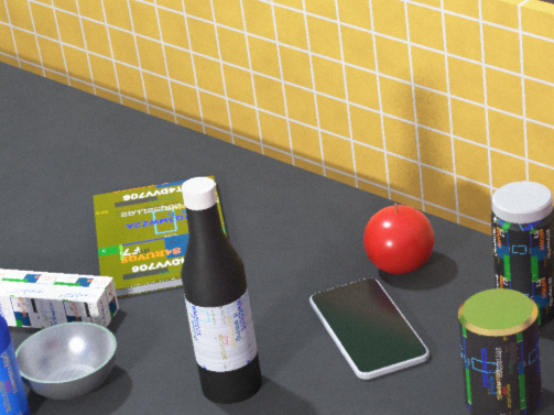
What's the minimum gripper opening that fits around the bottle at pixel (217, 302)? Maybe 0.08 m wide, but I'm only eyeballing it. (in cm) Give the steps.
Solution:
Distance from the camera ≈ 163.0 cm
Endpoints: (184, 295), (246, 285)
Size in the image = √((246 - 184)² + (295 - 285)²) = 63 px
Focal length ≈ 1730 px
Real size = distance from the camera · size in the image / focal length = 163.0 · 63 / 1730 = 5.9 cm
